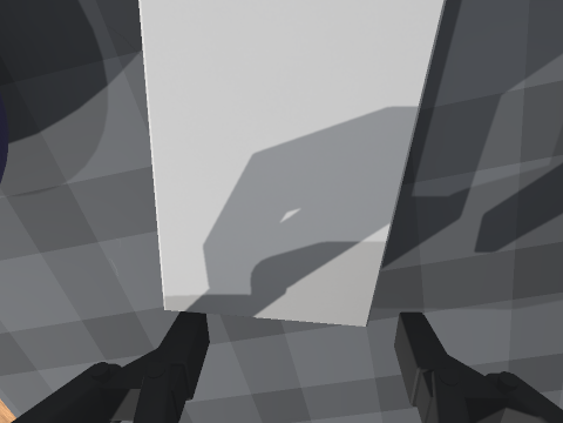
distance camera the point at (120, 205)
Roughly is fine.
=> Roughly 13 centimetres
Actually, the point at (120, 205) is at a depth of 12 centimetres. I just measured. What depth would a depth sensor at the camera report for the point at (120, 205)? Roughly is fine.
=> 12 centimetres
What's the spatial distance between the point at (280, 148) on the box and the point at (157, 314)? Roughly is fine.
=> Roughly 9 centimetres
